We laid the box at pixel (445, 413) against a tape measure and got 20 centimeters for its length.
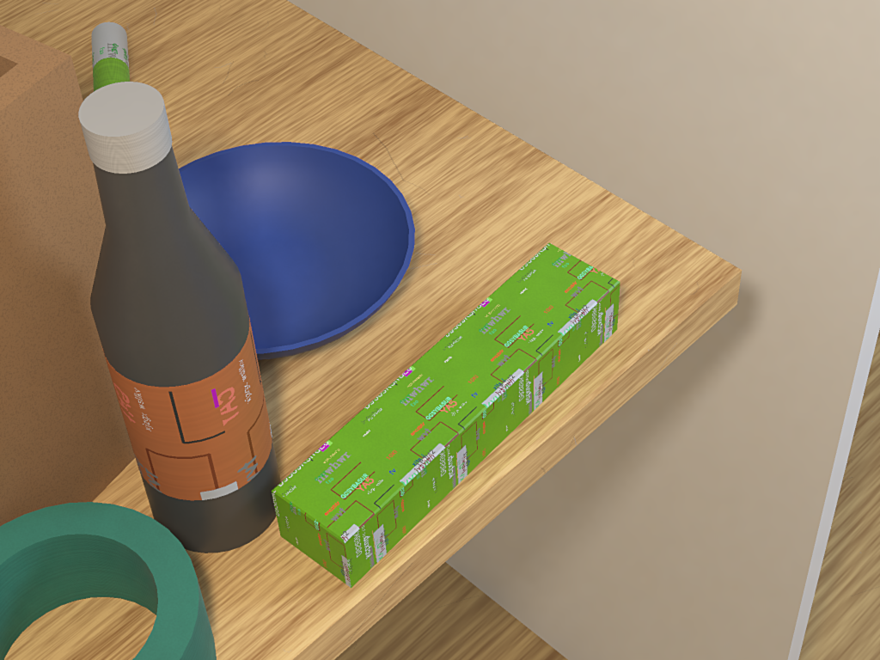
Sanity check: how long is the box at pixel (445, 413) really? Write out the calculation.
Actual size: about 20.0 cm (as stated)
Answer: 20.0 cm
